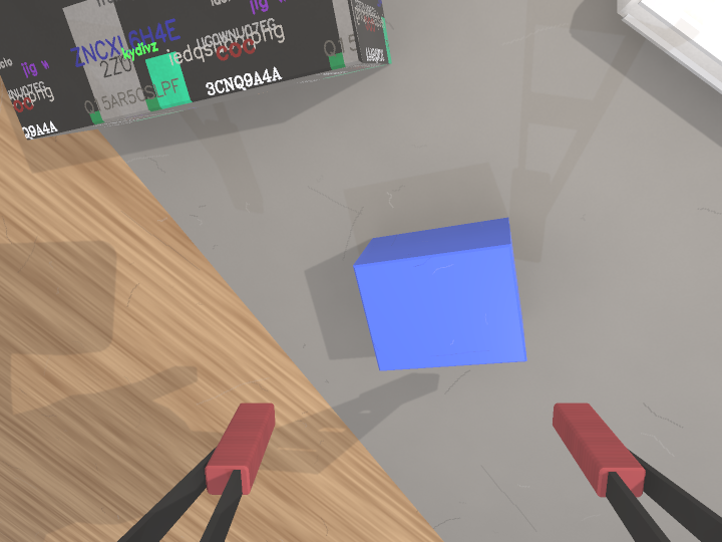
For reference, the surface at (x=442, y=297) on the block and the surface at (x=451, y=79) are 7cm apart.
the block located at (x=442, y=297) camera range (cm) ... 16
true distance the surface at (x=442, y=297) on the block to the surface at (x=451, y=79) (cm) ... 7
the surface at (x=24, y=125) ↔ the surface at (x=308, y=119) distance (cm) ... 9
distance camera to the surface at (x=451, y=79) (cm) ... 16
